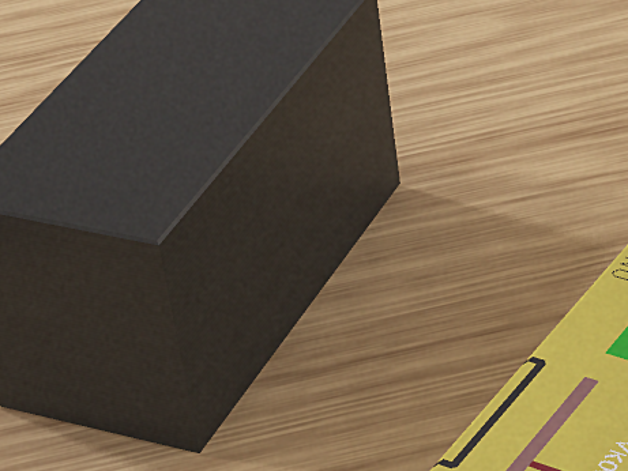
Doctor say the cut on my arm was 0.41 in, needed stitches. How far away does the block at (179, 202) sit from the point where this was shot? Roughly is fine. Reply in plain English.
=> The block at (179, 202) sits about 12 in away.
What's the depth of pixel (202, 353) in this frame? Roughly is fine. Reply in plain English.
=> Its depth is about 12 in.
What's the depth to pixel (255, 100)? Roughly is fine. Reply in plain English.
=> I'd say 12 in.
